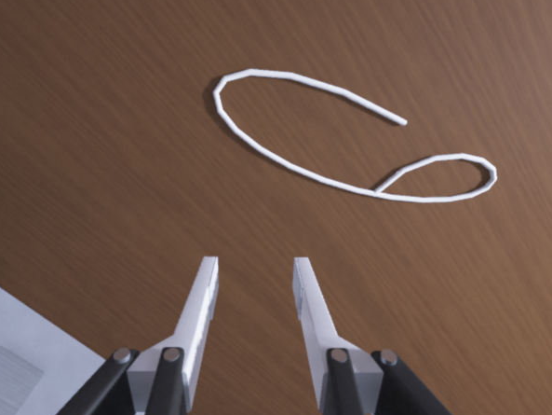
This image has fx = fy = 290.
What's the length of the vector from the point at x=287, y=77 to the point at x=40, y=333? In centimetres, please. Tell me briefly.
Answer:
Going straight from the point at x=287, y=77 to the point at x=40, y=333 covers 164.9 centimeters.
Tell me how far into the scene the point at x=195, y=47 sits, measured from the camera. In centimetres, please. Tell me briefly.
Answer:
Seen from the camera, the point at x=195, y=47 lies at a depth of 17.7 centimeters.
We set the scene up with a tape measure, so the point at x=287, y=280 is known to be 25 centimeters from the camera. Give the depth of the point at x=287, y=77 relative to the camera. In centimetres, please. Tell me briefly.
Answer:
The point at x=287, y=77 sits 18.6 centimeters from the camera.
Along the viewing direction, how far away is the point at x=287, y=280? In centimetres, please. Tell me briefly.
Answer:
Seen from the camera, the point at x=287, y=280 lies at a depth of 25 centimeters.
